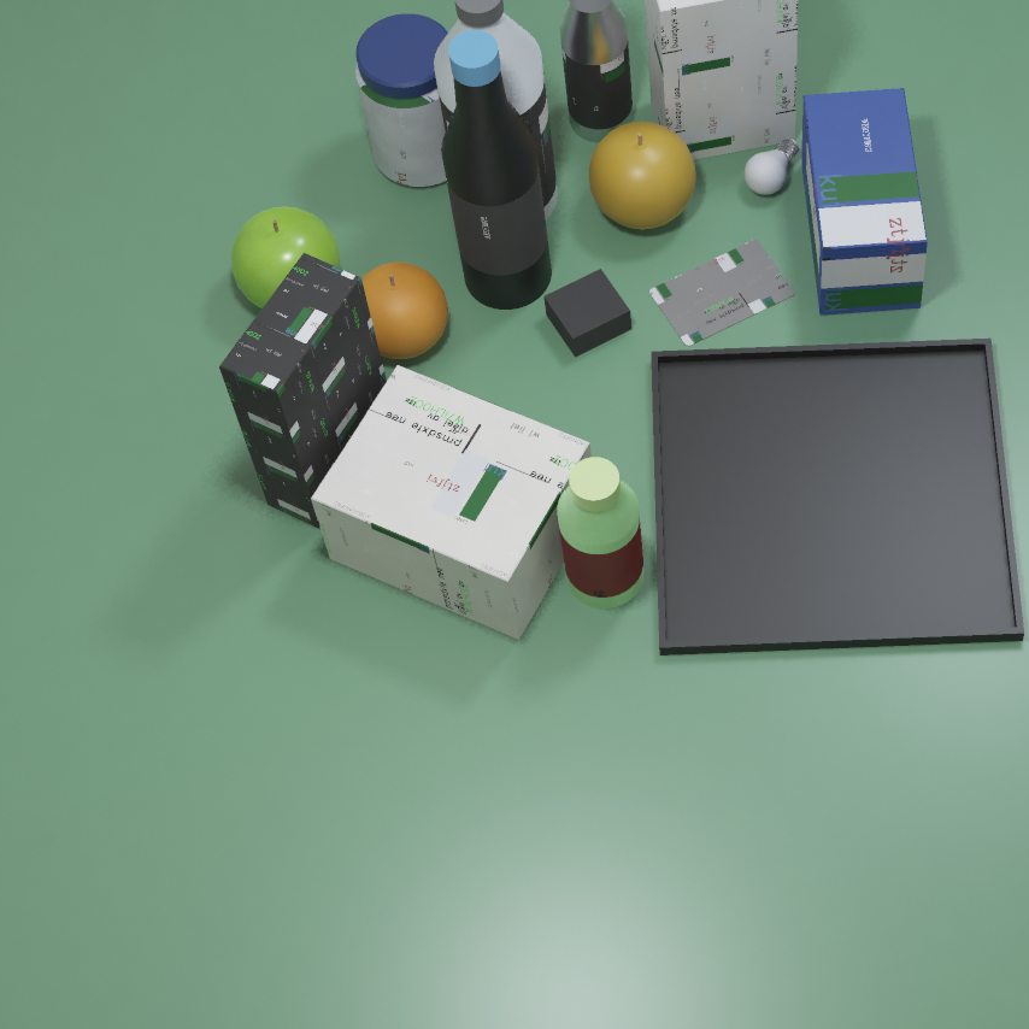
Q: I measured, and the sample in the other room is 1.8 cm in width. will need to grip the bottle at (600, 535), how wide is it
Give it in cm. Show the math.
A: Depth ≈ 144.2 cm
Opposite edges: (561, 537), (640, 528)
Apparent size = sqrt((640 - 561)^2 + (537 - 528)^2) = 80 px
Focal length ≈ 2390 px
Real size = depth * apparent size / focal length = 144.2 * 80 / 2390 = 4.8 cm
